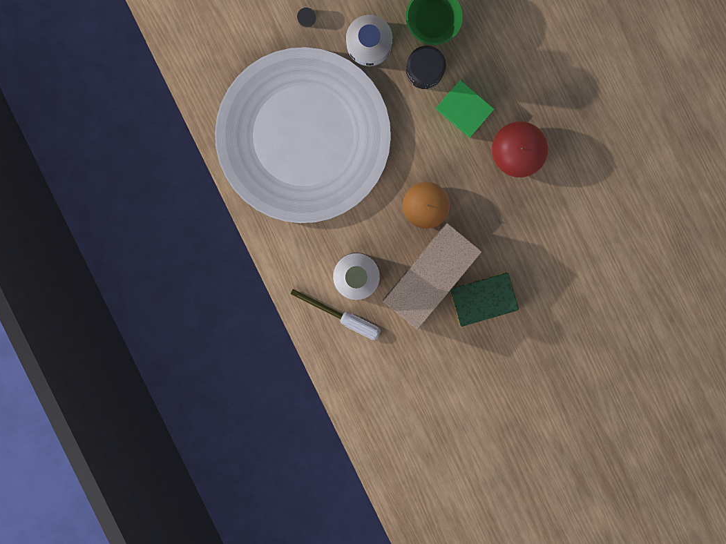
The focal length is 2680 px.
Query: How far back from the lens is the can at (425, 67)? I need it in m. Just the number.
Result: 3.64
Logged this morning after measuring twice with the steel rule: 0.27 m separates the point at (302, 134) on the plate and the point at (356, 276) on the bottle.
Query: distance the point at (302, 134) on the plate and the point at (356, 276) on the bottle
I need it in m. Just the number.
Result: 0.27
